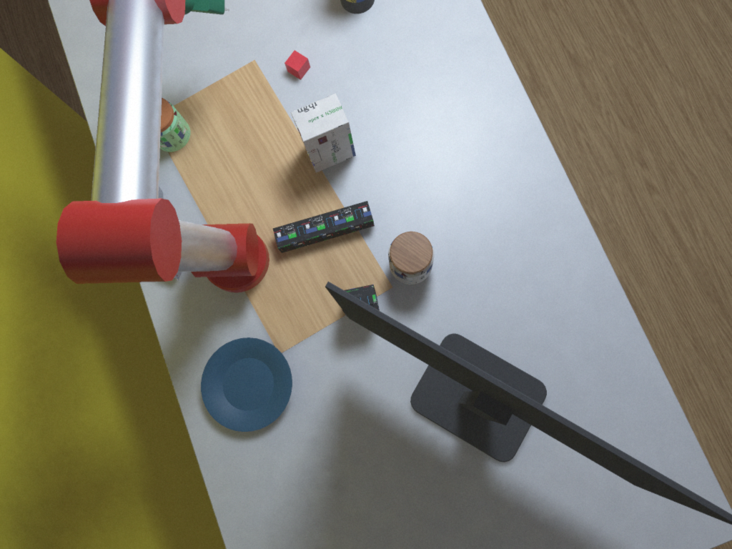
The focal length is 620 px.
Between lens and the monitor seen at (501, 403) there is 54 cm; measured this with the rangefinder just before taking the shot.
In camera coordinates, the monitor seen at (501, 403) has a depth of 54 cm.
